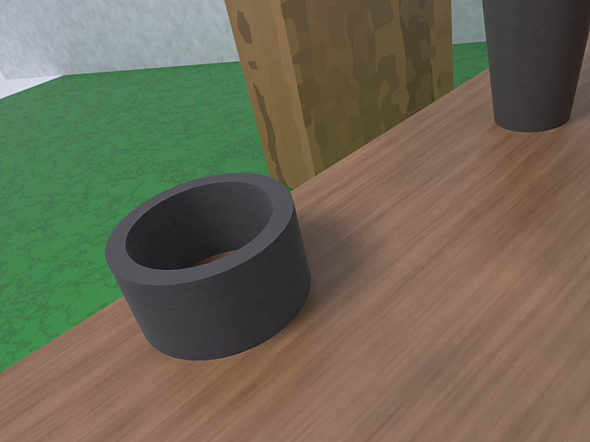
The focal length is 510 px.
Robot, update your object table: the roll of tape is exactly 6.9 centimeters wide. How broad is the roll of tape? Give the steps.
Actual size ≈ 6.9 cm (as stated)
Answer: 6.9 cm
